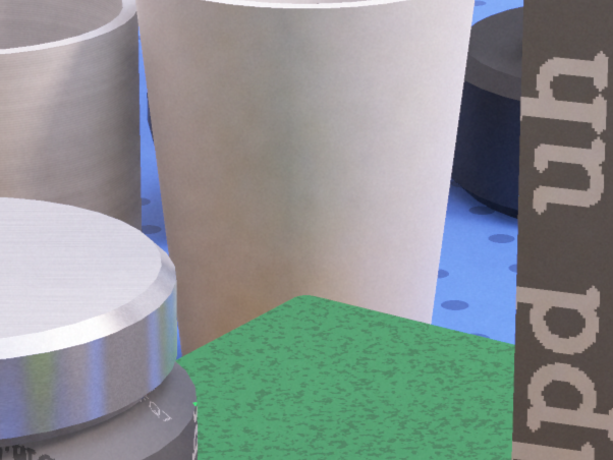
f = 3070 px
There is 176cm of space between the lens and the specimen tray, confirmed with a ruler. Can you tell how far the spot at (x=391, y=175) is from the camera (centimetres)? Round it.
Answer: About 58cm from the camera.
